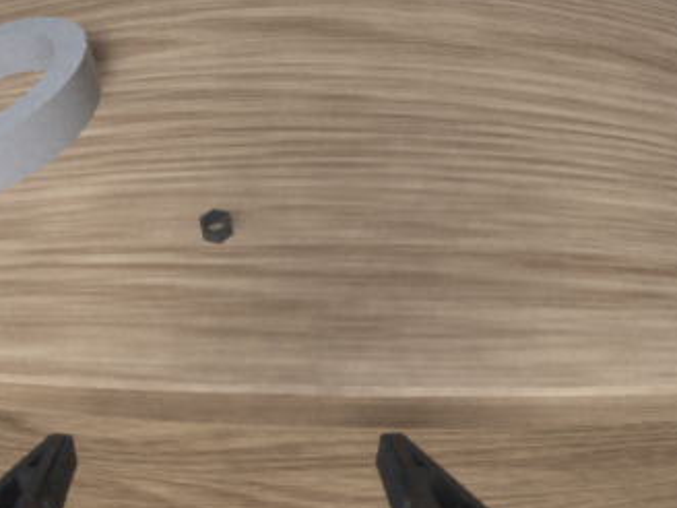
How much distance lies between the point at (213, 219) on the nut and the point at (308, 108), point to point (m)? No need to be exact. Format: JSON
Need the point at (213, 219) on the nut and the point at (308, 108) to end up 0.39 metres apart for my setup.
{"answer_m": 0.07}
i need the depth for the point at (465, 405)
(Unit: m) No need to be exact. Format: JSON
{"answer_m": 0.15}
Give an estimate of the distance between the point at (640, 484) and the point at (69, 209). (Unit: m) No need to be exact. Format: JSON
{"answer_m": 0.92}
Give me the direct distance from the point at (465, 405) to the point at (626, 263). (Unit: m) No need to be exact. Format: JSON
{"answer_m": 0.08}
